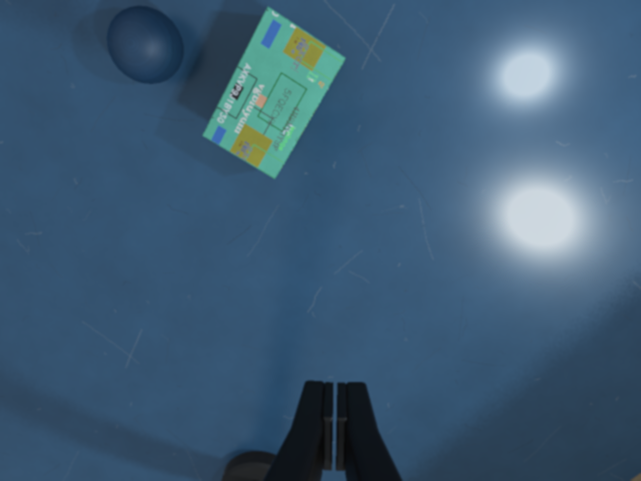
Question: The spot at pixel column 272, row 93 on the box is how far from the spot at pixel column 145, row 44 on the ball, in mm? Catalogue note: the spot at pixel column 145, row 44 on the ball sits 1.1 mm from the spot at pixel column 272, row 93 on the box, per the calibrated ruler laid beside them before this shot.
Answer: About 100 mm, going by the photo. Is 1.1 mm a typo?

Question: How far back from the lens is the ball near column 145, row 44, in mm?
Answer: 330 mm

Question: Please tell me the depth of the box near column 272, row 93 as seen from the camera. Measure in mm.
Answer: 331 mm

